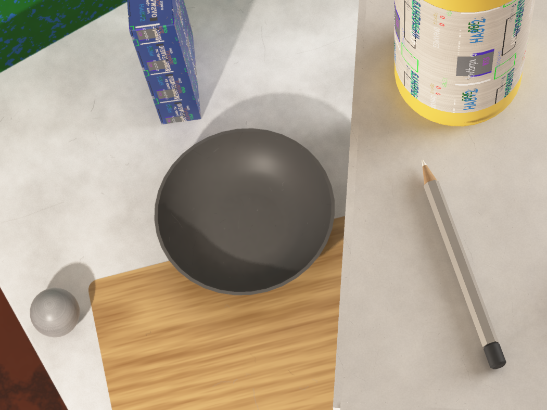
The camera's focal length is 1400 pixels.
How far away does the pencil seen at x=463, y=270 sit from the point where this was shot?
approximately 26.5 in

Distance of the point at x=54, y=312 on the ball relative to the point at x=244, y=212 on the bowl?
approximately 7.6 in

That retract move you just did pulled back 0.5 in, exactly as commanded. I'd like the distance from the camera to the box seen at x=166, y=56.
approximately 47.3 in

